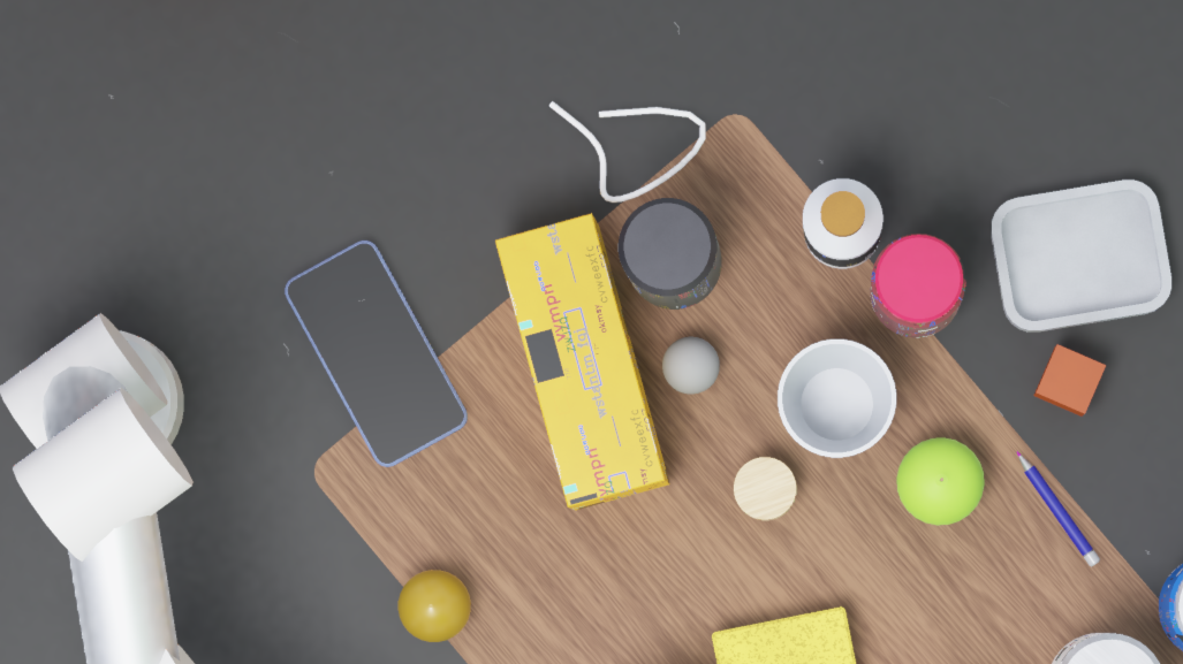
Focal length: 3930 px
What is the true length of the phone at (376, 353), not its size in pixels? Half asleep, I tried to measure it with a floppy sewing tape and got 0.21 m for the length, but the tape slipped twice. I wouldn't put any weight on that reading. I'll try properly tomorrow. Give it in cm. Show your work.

Distance ≈ 273.4 cm
Opposite edges: (325, 260), (427, 446)
Size in pixels = √((427 - 325)² + (446 - 260)²) = 212 px
Physical size = distance · size in pixels / focal length = 273.4 · 212 / 3930 = 14.7 cm
